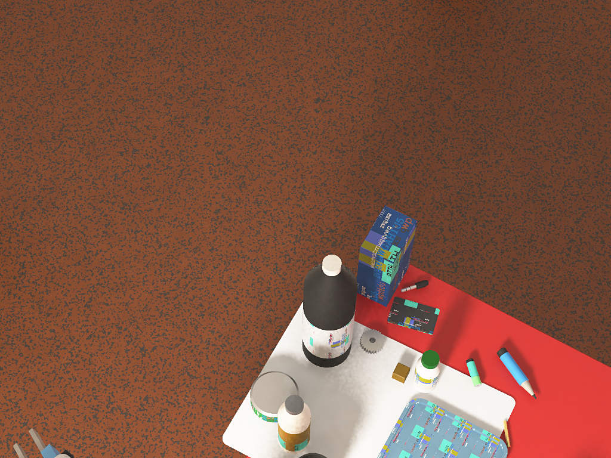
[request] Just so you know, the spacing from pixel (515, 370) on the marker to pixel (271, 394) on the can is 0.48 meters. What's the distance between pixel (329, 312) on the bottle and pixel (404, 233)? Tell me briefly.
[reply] 0.25 meters
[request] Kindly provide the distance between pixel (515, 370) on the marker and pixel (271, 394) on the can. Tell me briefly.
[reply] Straight line: 0.48 meters.
